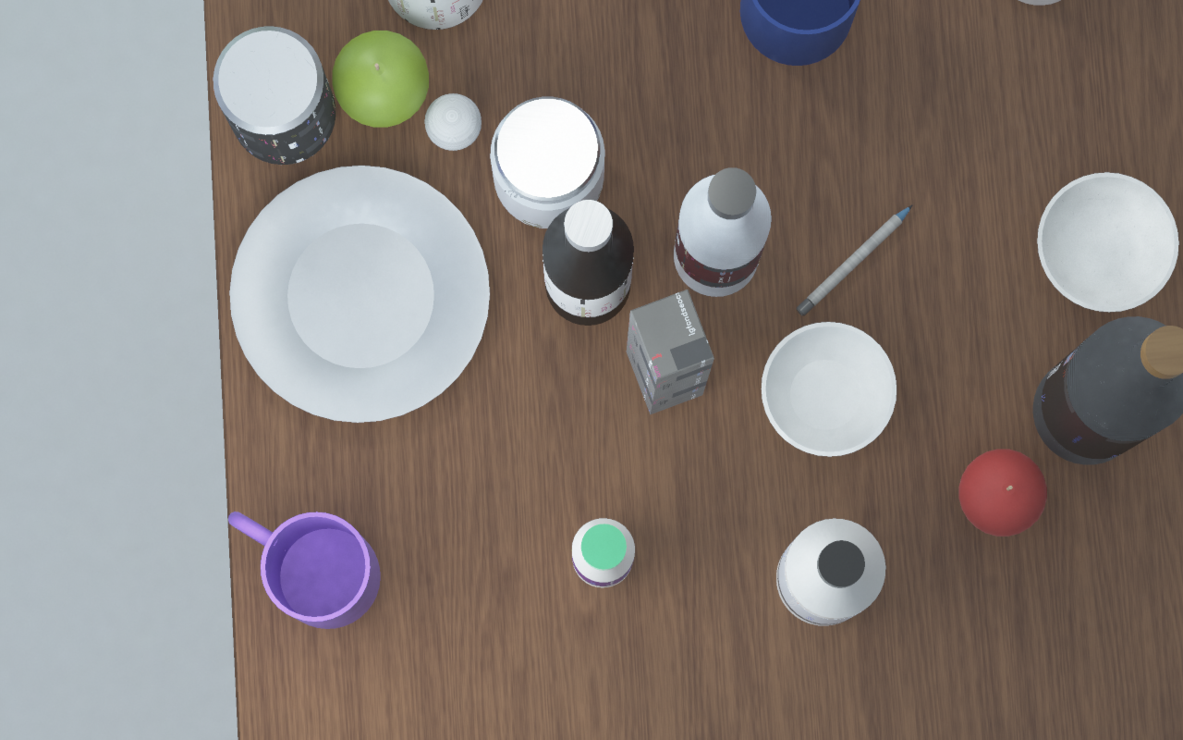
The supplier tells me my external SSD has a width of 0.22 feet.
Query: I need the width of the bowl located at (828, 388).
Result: 0.3 feet.
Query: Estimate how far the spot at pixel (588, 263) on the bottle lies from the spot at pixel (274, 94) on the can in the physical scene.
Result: 0.8 feet.
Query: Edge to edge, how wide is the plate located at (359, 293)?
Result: 0.6 feet.
